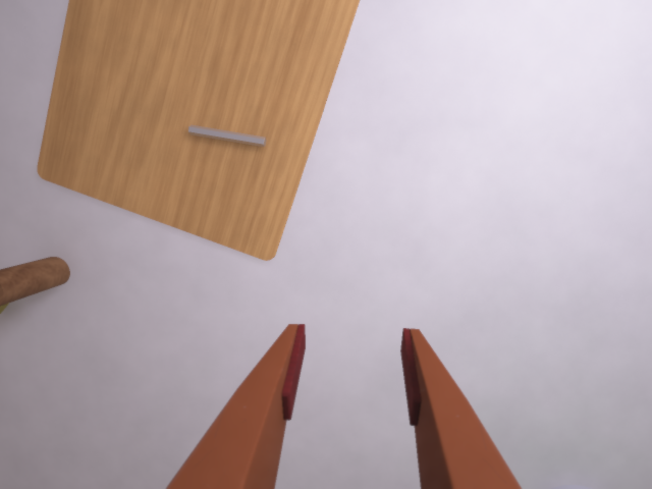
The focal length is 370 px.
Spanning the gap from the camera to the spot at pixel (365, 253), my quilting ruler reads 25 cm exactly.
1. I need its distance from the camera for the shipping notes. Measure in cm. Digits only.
25
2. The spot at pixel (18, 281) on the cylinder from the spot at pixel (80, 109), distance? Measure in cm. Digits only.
11.5
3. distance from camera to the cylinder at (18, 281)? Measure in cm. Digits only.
24.1
